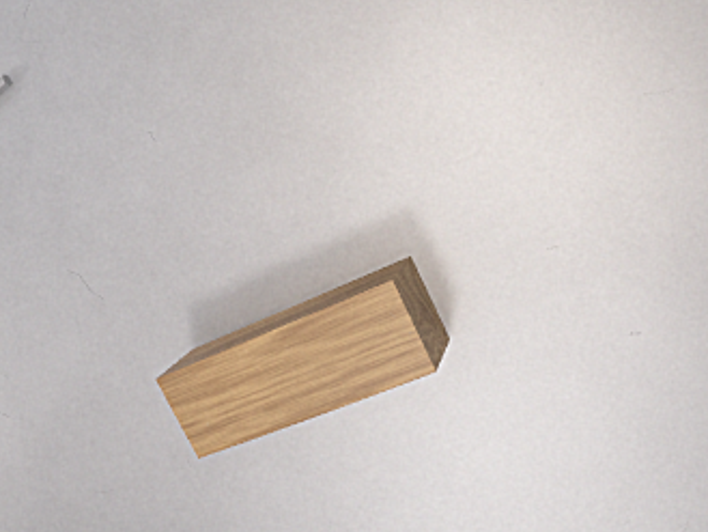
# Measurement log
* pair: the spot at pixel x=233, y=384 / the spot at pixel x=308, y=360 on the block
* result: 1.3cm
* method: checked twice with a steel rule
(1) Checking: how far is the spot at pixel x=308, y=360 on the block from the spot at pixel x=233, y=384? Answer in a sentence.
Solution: Going straight from the spot at pixel x=308, y=360 on the block to the spot at pixel x=233, y=384 covers 1.3cm.
